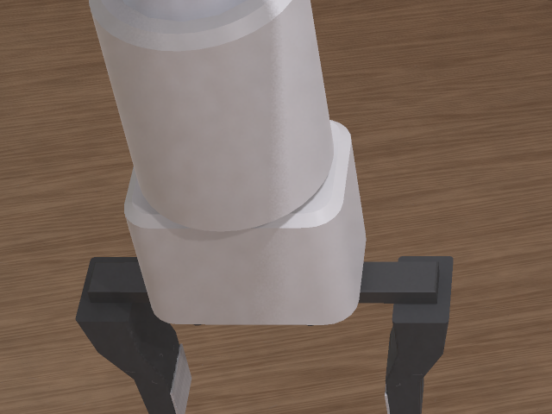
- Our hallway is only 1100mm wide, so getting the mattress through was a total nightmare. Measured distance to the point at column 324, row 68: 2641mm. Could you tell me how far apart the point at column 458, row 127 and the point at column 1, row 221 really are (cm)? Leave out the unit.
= 63.9
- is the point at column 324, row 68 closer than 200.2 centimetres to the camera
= No
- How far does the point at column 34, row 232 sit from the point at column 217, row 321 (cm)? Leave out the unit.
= 181.2
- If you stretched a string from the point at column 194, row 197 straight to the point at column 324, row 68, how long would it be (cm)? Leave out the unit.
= 226.3
